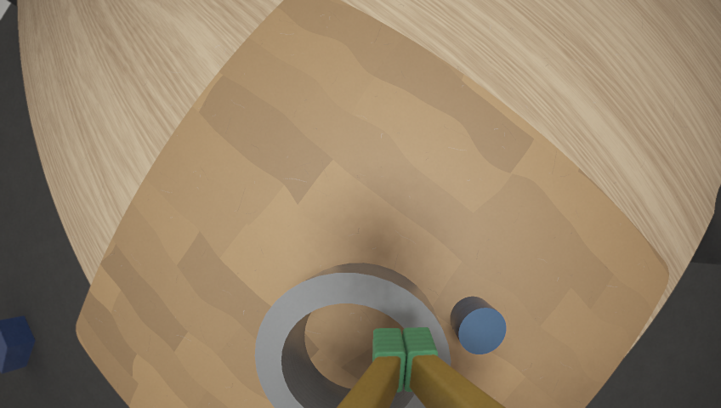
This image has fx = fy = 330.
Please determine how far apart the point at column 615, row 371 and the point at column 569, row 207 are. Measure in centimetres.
118.1cm.

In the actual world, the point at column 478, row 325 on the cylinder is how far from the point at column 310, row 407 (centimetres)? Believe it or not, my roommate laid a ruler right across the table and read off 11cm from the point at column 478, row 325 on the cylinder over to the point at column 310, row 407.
11cm.

